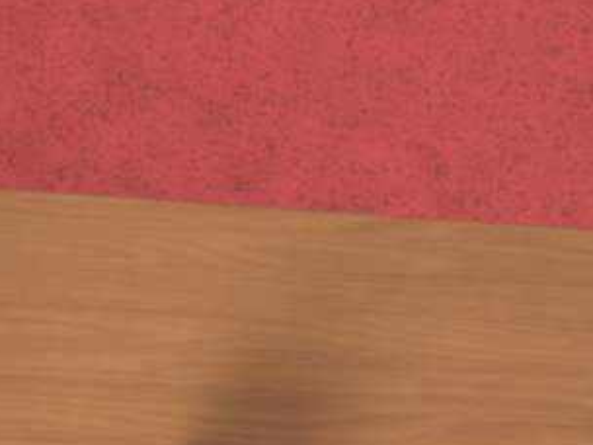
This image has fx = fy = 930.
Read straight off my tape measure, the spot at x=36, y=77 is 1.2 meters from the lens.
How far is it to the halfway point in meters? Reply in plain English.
It works out to 0.6 meters.
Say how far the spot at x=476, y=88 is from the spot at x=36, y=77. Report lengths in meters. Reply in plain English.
It comes to 0.54 meters.
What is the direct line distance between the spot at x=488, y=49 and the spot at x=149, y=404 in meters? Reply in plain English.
Straight line: 0.892 meters.
